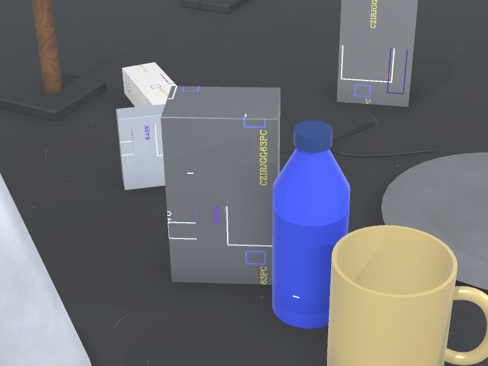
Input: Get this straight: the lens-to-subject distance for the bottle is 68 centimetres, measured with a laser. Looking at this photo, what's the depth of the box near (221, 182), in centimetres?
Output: 73.3 centimetres.
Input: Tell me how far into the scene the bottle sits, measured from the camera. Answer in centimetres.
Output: 68 centimetres.
